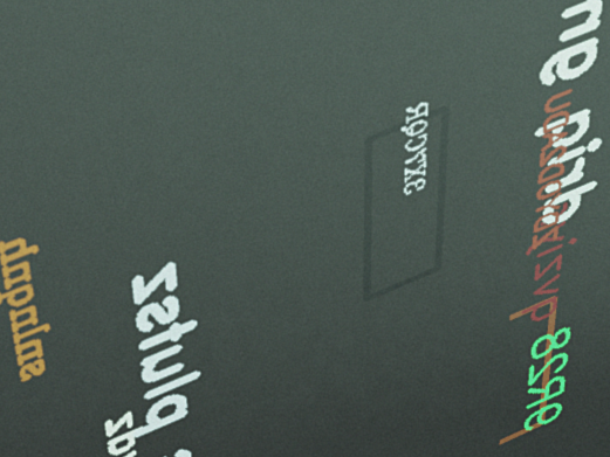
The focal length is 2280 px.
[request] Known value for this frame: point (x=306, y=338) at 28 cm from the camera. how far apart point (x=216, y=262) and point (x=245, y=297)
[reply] 0.9 cm
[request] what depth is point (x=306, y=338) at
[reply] 28 cm
